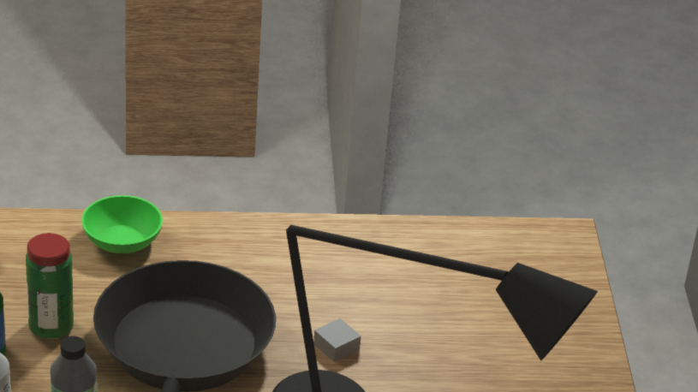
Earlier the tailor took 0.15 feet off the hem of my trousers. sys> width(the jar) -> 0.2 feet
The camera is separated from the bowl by 9.8 feet.
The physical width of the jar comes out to 0.2 feet.
